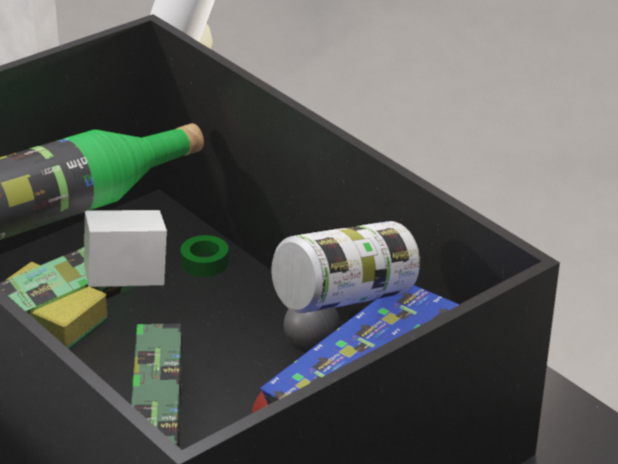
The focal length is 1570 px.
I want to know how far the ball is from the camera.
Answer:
about 1.54 m
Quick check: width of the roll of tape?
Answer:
about 0.05 m
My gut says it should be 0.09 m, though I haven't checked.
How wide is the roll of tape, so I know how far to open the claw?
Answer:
about 0.05 m
